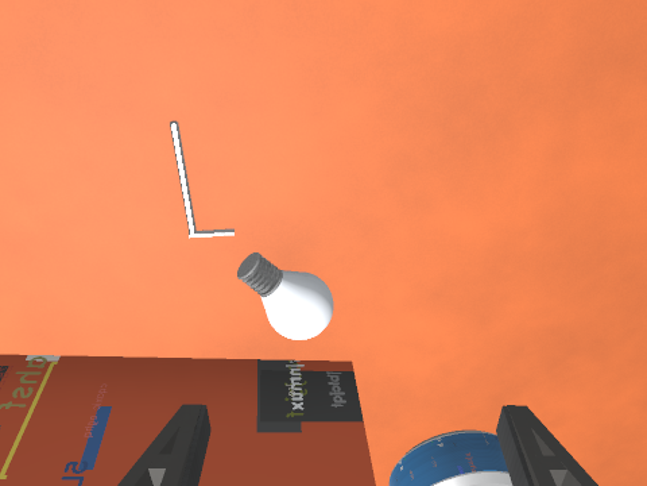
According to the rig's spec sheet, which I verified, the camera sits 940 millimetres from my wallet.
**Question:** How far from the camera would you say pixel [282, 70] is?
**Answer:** Around 190 millimetres.

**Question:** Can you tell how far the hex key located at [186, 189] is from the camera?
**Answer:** Around 209 millimetres.

